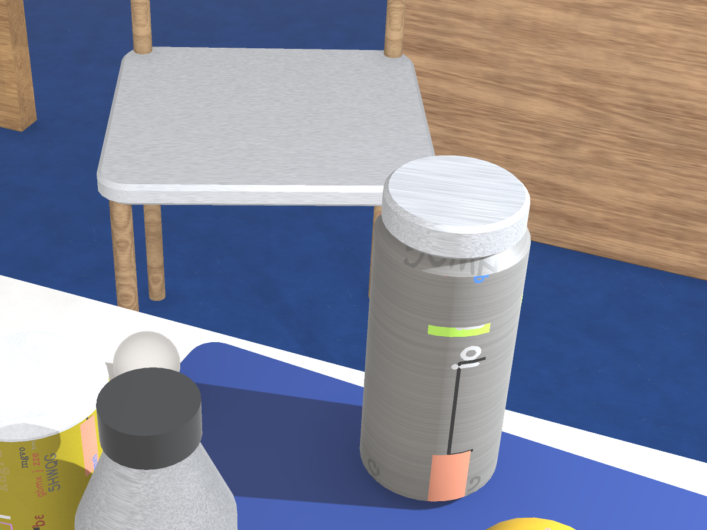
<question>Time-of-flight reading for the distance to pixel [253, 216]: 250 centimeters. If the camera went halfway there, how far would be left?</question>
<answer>125 centimeters</answer>
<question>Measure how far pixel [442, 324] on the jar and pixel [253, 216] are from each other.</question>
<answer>200.9 centimeters</answer>
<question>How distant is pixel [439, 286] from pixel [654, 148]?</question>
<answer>185.8 centimeters</answer>
